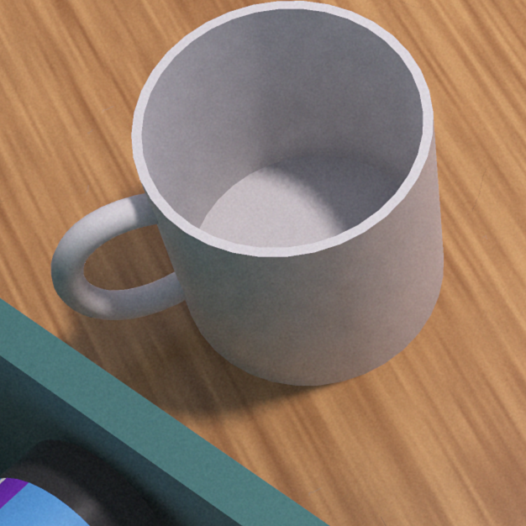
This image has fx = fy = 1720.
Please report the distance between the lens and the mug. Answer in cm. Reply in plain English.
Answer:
The scene depth at the mug is 61 cm.
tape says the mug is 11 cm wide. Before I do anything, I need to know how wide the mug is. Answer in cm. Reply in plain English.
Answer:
The mug has a width of 11 cm.
